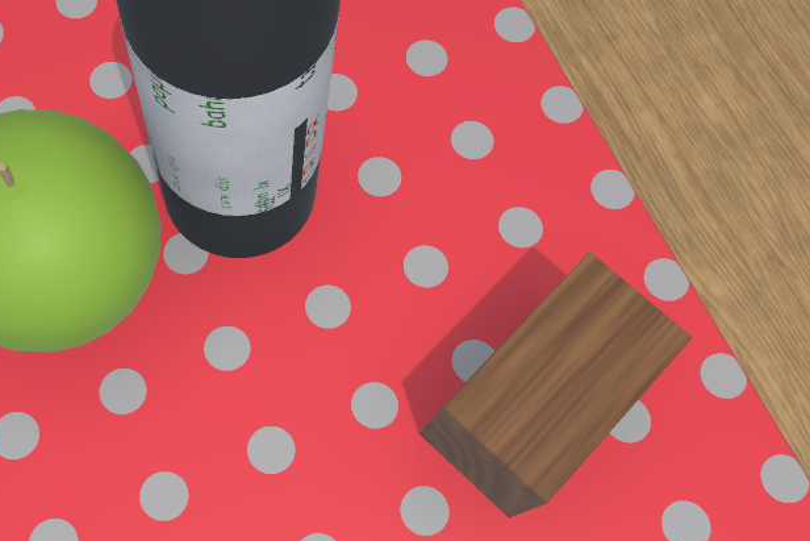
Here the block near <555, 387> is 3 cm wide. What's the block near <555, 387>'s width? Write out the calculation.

True span = 3.0 cm (your figure)
No estimate is needed, so the answer is 3.0 cm.
